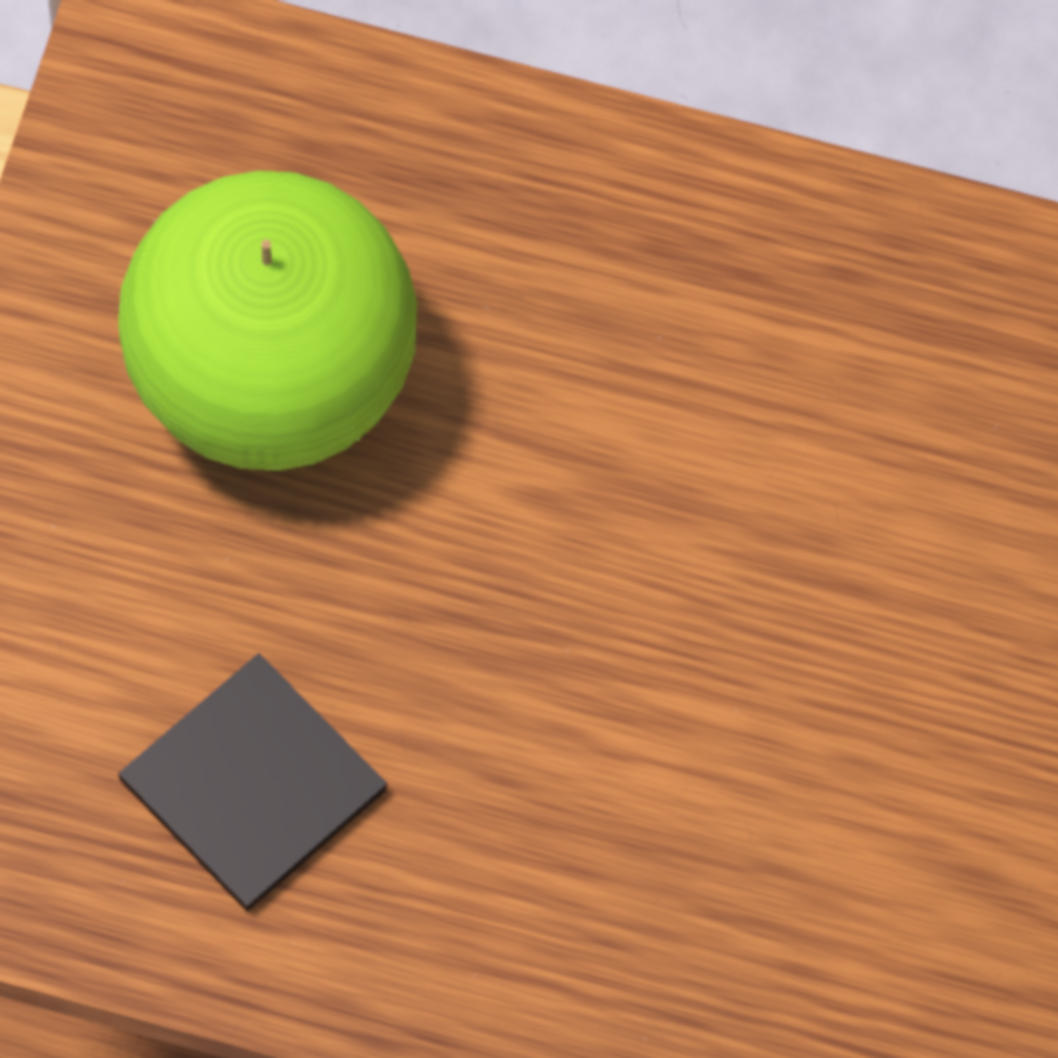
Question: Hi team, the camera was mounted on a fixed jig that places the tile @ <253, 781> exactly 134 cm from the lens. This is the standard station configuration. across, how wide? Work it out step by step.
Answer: Distance ≈ 134.0 cm (your figure)
Edge pixels: (182, 843), (323, 719)
Size in the image = √((323 - 182)² + (843 - 719)²) = 188 px
Focal length ≈ 5230 px
Physical size = distance × size in the image / focal length = 134.0 × 188 / 5230 = 4.8 cm
